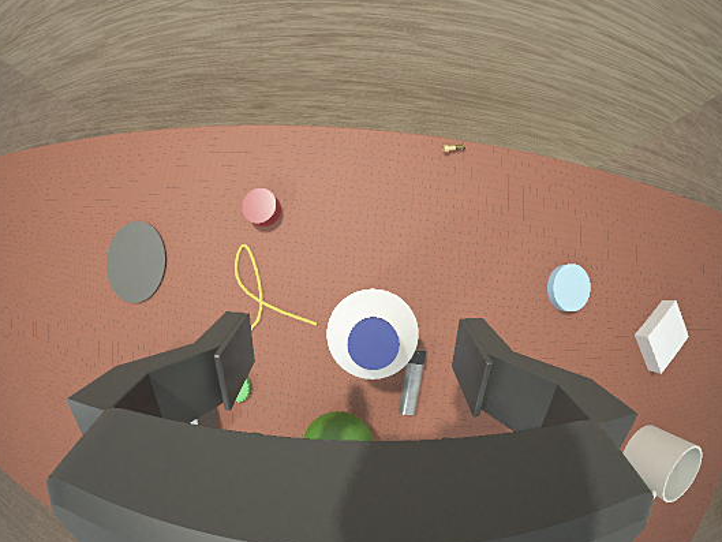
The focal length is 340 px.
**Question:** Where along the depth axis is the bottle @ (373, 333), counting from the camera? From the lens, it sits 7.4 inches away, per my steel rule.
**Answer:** 7.4 inches.

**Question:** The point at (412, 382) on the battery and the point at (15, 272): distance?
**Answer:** 24.3 inches.

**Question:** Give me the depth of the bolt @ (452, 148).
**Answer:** 12.8 inches.

